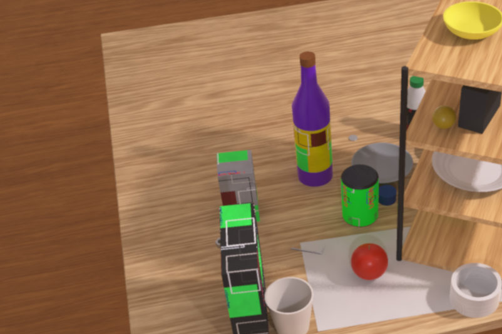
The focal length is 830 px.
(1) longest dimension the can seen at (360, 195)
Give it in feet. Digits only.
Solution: 0.4
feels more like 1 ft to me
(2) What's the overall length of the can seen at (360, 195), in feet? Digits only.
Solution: 0.4
